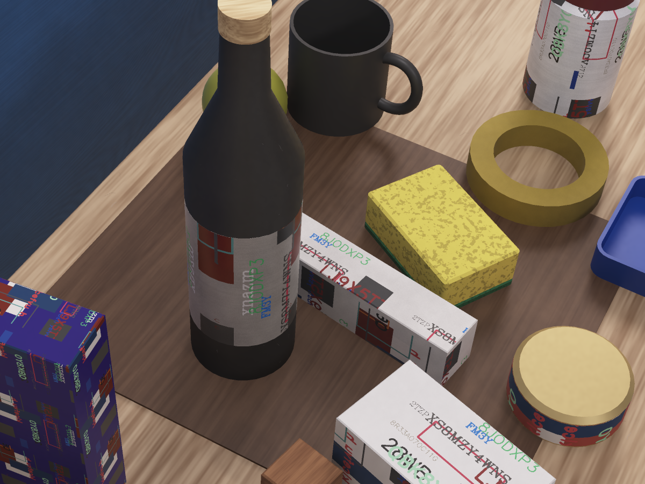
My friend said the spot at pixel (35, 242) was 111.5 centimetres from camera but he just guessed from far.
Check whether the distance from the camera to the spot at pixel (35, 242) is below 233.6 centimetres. yep
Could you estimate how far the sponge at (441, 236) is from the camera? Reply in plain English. 92.3 centimetres, roughly.
